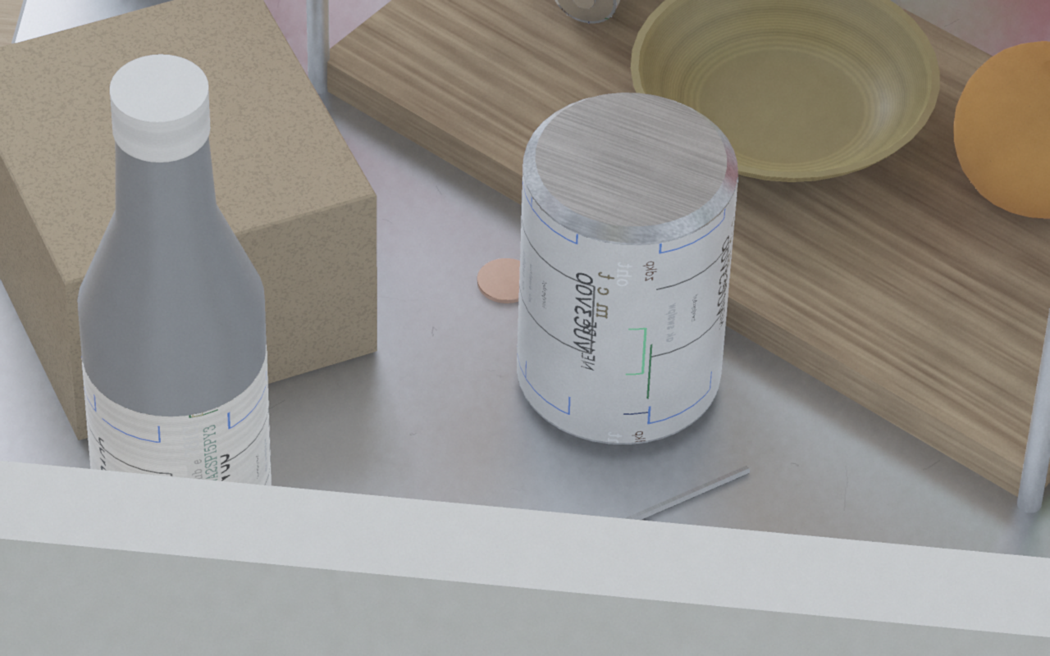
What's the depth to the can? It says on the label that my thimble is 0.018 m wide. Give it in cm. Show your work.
Real size ≈ 7.3 cm
Edge pixels: (520, 265), (729, 271)
Size in pixels = sqrt((729 - 520)^2 + (271 - 265)^2) = 209 px
Focal length ≈ 4080 px
Distance = focal length * real size / size in pixels = 4080 * 7.3 / 209 = 142.5 cm
